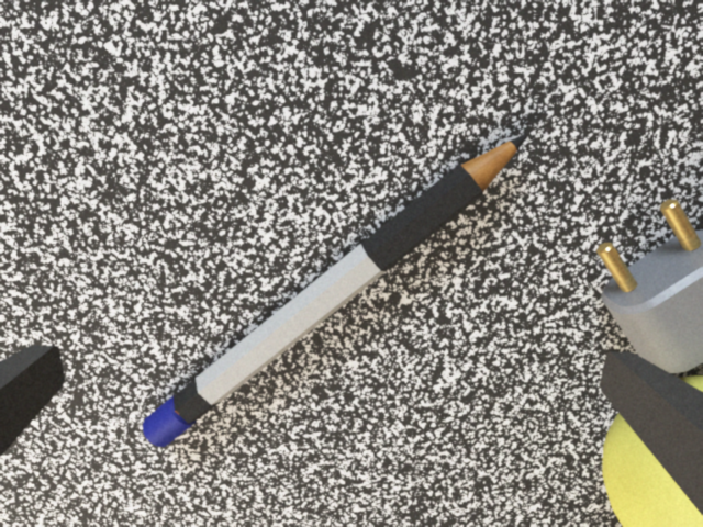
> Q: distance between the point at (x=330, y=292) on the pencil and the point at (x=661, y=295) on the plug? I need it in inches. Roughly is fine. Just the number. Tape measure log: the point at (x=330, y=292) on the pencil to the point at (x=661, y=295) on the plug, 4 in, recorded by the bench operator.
4
